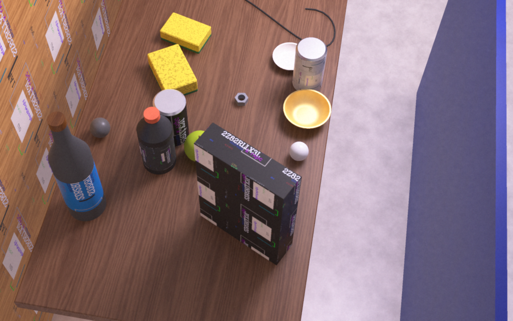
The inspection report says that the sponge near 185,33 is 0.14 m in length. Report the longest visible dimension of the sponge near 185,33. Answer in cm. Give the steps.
Actual size: about 14.0 cm (from the question)
No estimate is needed, so the answer is 14.0 cm.
